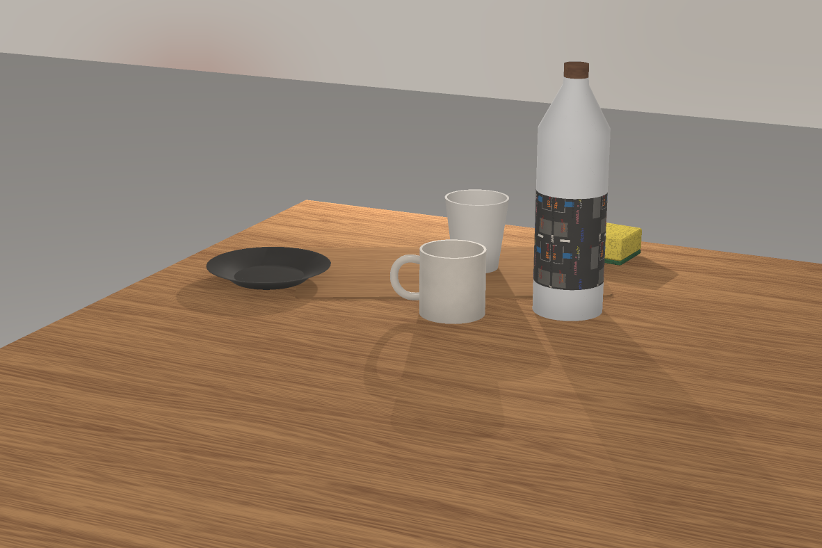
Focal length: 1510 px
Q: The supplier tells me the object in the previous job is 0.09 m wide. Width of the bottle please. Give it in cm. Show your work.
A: Distance from the camera ≈ 182.5 cm
Endpoints: (536, 190), (607, 192)
Size in pixels = √((607 − 536)² + (192 − 190)²) = 71 px
Actual size = distance from the camera × size in pixels ÷ focal length = 182.5 × 71 ÷ 1510 = 8.6 cm
